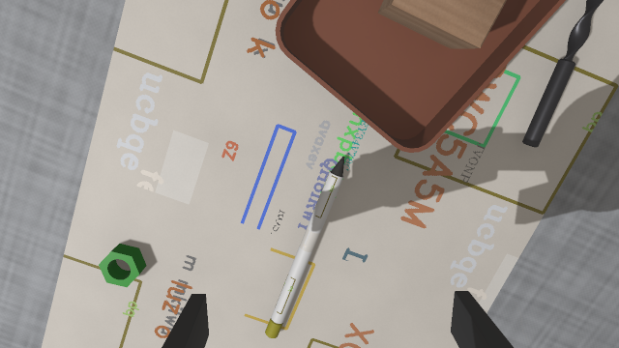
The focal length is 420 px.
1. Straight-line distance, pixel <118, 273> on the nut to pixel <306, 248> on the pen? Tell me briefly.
Around 0.1 metres, point to point.
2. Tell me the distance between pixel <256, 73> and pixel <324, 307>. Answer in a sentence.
It comes to 0.14 metres.
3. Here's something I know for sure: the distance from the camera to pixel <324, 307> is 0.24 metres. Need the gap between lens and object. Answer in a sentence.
It's 0.24 metres away.
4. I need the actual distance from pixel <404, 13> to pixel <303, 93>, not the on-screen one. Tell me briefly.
Straight line: 0.06 metres.
